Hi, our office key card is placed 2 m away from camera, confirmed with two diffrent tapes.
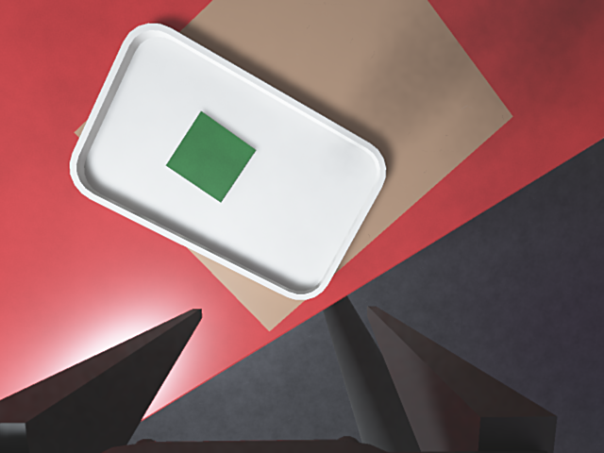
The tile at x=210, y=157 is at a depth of 0.22 m.
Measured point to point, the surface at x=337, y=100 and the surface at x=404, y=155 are 0.08 m apart.
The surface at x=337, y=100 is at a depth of 0.23 m.
